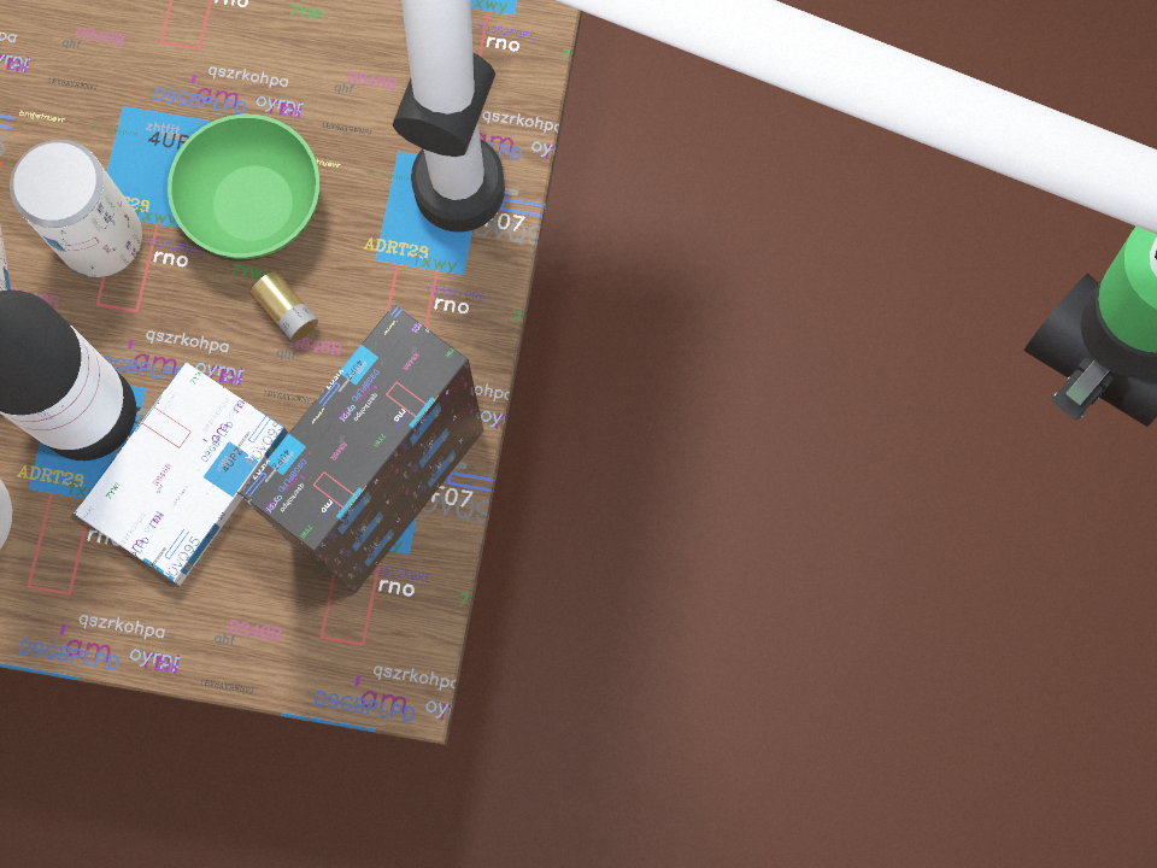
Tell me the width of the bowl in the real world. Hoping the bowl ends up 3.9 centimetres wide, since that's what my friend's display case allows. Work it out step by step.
Depth ~ 129.3 cm
Edge pixels: (168, 186), (318, 186)
Apparent size = 318 - 168 = 150 px
Focal length ~ 1700 px
True size = depth * apparent size / focal length = 129.3 * 150 / 1700 = 11.4 cm
